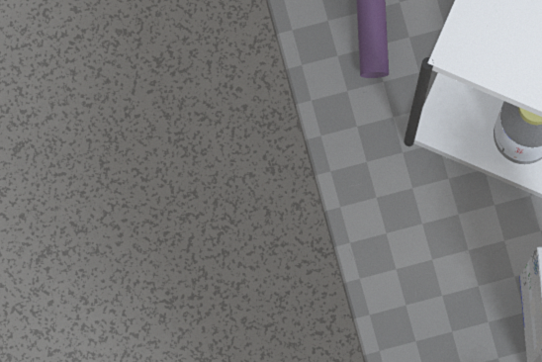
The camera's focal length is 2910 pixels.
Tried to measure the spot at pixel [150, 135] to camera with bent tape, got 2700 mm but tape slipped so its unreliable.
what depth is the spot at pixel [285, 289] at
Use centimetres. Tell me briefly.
Approximately 320 cm.
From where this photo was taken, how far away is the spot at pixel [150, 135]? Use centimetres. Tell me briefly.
About 323 cm.
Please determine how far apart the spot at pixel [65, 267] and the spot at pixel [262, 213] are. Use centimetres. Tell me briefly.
Close to 22 cm.
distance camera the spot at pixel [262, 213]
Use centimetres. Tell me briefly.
Maybe 321 cm.
